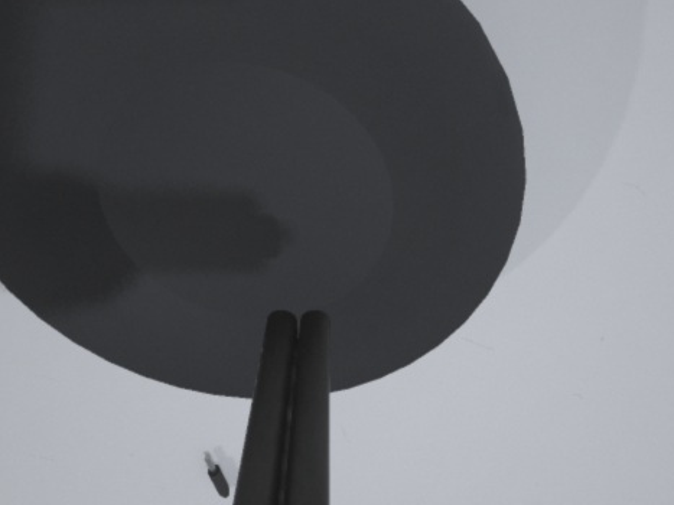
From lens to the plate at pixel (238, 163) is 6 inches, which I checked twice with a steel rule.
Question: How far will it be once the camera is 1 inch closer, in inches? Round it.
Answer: 5 inches.

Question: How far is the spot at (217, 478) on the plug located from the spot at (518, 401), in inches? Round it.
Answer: Around 9 inches.

